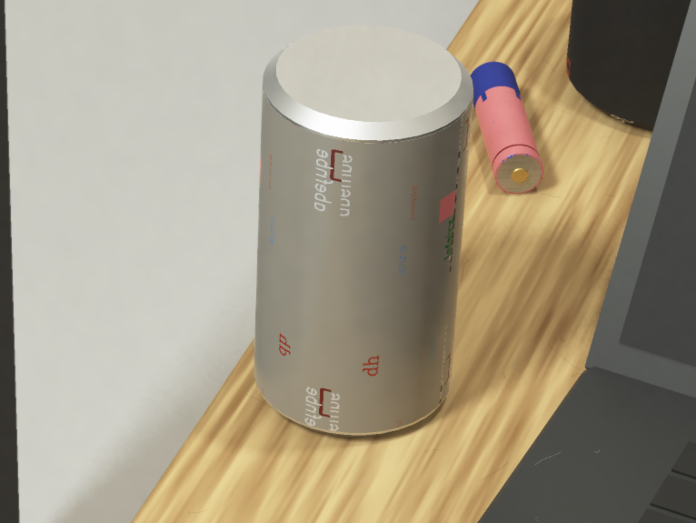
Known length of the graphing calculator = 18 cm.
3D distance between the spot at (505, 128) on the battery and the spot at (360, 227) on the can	19 cm
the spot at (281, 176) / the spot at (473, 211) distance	17 cm
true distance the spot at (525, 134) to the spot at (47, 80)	124 cm
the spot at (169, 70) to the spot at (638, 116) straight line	122 cm
